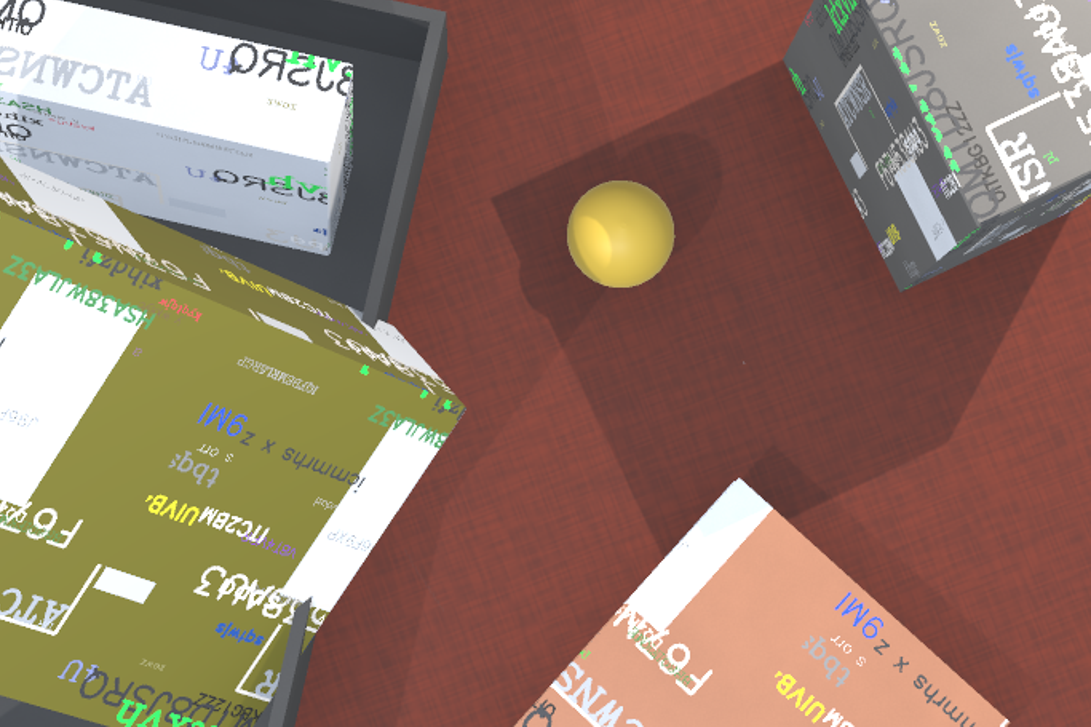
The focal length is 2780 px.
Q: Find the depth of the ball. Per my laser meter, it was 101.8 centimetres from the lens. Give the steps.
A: Distance from the camera = 101.8 cm (as stated)
There's nothing to calculate: the depth is 101.8 cm.
